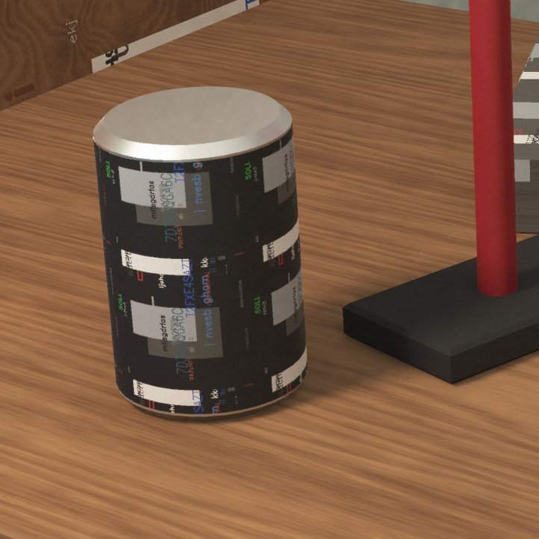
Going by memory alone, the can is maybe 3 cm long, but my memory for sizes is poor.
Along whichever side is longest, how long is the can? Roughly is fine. 13 cm
